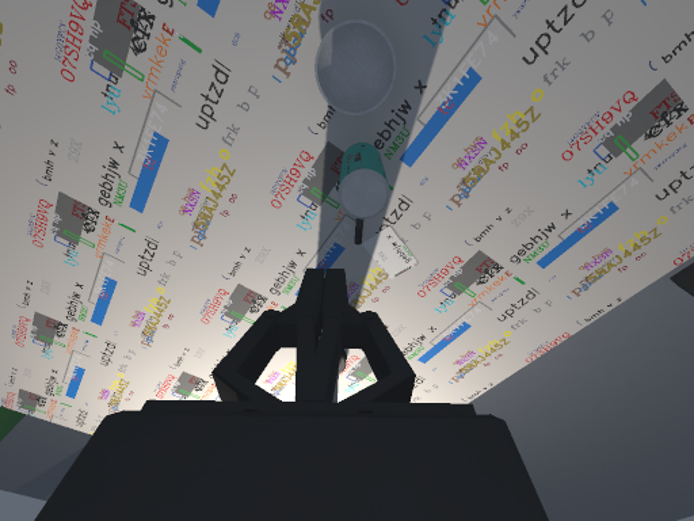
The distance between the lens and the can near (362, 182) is 305 mm.
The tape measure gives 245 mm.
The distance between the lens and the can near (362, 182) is 245 mm.
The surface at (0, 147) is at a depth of 343 mm.
